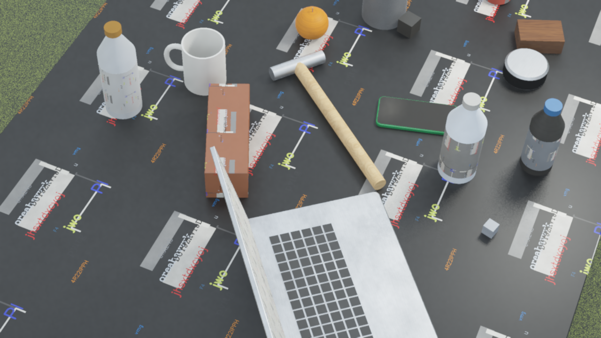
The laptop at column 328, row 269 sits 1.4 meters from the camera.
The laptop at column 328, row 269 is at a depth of 1.4 meters.
